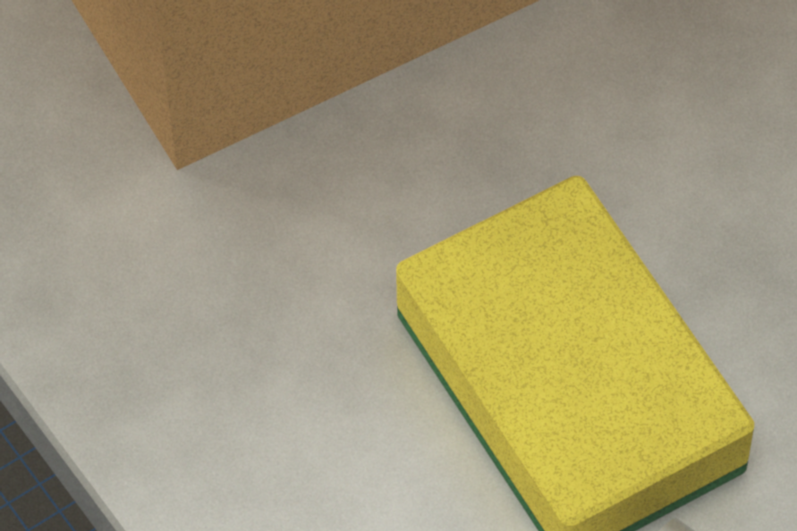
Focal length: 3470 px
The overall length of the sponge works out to 111 millimetres.
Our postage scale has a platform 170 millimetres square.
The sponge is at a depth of 1088 millimetres.
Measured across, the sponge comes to 75 millimetres.
